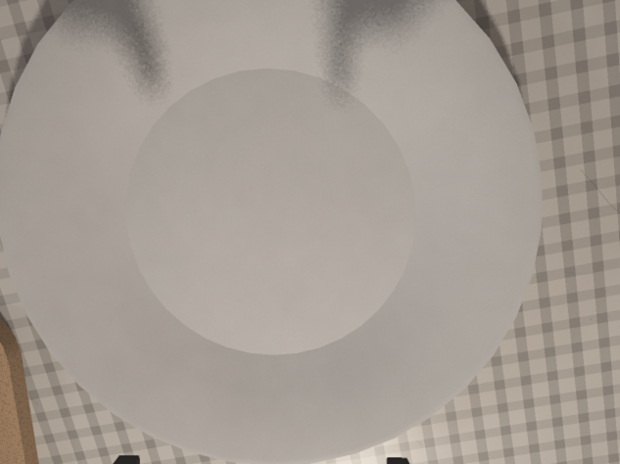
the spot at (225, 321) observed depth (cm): 23.3
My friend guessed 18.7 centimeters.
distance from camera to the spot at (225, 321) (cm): 23.3
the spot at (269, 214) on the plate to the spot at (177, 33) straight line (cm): 9
